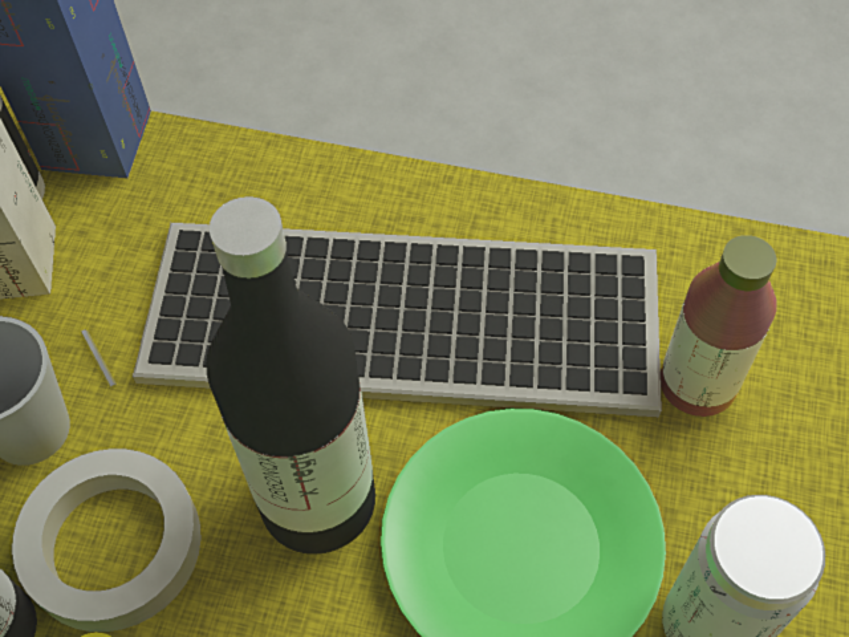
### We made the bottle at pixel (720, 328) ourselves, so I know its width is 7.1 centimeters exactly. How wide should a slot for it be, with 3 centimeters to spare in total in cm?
That would be 10.1 centimeters.

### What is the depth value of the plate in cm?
The plate sits 97 centimeters from the camera.

